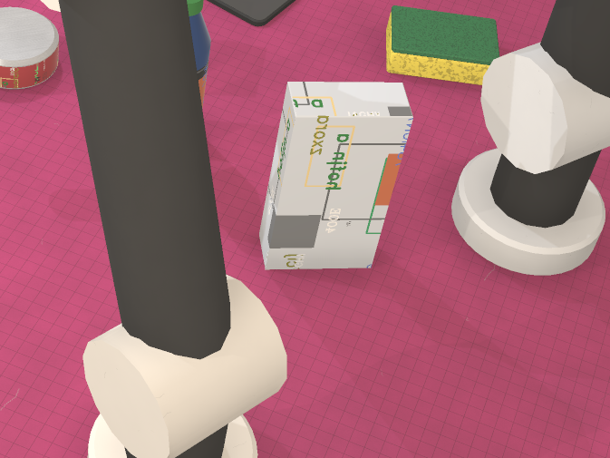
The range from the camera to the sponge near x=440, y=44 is 133 cm.
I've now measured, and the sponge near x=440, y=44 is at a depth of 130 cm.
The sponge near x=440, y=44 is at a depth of 130 cm.
